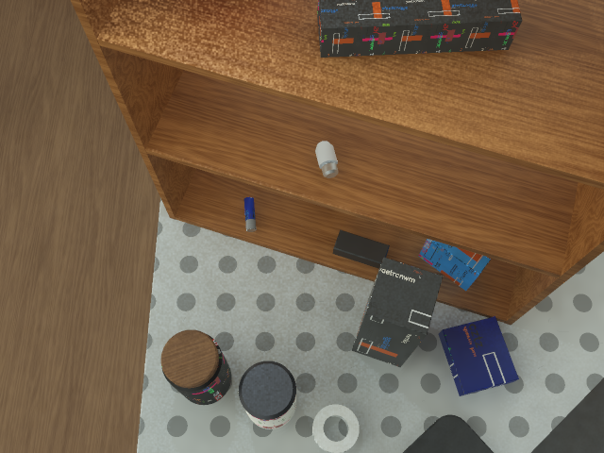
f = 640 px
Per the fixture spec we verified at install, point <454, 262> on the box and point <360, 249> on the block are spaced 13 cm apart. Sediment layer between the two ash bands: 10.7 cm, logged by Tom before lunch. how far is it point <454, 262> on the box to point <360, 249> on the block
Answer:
13 cm.
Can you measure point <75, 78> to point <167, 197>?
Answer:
149.7 cm.
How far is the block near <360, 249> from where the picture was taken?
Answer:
90 cm.
